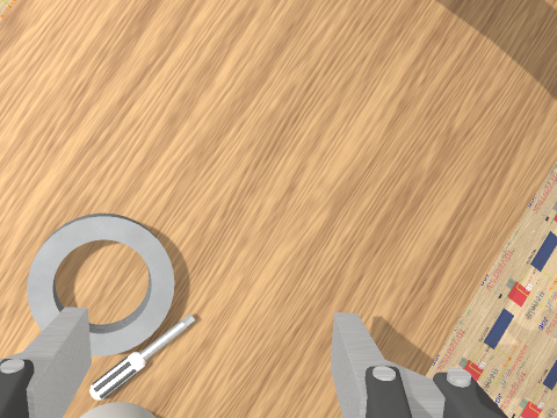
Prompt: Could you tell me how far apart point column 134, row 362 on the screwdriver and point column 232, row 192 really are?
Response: 167 millimeters

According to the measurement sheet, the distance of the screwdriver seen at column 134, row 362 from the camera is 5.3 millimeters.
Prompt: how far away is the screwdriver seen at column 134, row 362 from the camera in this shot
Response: I think there's been a mix-up: it looks like 438 millimeters, not 5.3 millimeters.

